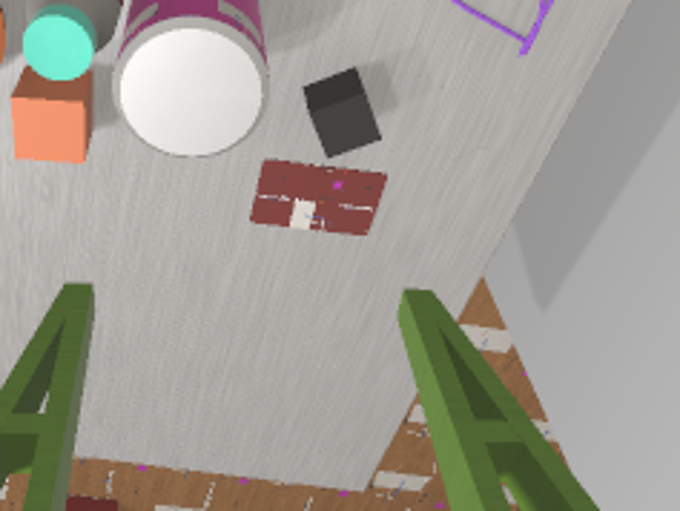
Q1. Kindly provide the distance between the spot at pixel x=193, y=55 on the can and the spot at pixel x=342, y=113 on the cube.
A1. 0.134 m

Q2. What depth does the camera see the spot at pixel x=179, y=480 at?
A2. 1.871 m

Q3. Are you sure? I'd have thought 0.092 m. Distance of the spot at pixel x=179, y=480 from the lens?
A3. 1.871 m

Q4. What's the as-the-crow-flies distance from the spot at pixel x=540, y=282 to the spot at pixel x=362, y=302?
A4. 0.449 m

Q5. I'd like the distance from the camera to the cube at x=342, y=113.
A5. 0.434 m

